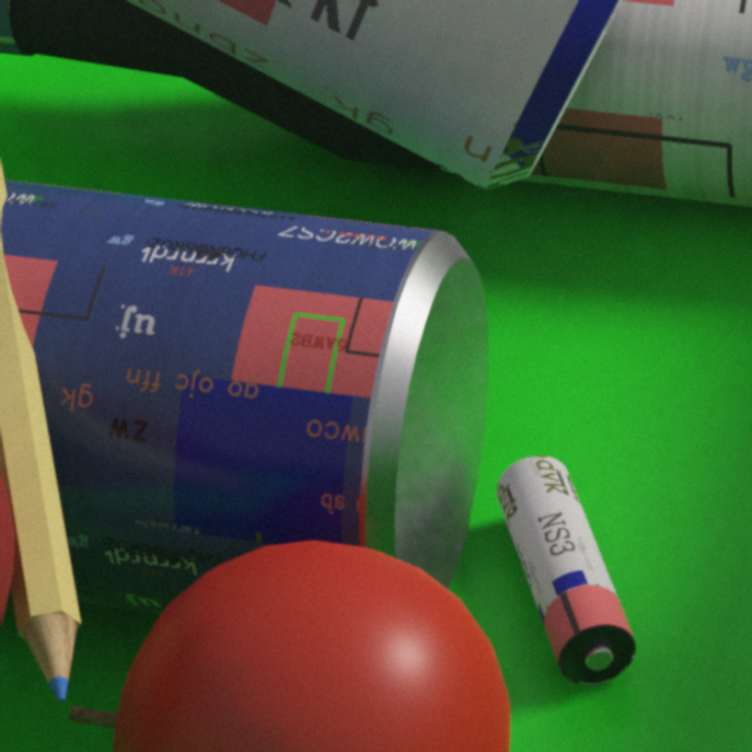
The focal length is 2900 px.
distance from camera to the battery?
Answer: 0.524 m
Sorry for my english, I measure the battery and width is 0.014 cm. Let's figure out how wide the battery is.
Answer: About 0.014 m, going by the photo. Is 0.014 cm a typo?
